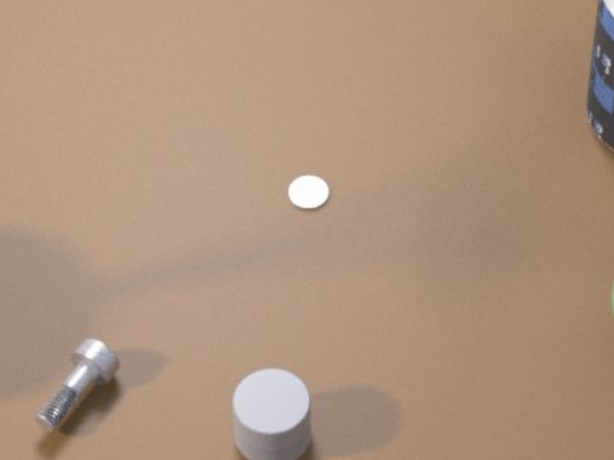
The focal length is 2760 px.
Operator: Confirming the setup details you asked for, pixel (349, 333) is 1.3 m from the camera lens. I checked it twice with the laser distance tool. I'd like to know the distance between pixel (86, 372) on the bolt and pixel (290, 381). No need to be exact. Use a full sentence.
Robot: Measured point to point, pixel (86, 372) on the bolt and pixel (290, 381) are 0.1 m apart.
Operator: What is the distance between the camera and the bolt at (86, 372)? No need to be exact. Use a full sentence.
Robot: The camera sees the bolt at (86, 372) at a depth of 1.3 m.
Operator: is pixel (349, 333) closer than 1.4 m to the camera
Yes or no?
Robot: Yes
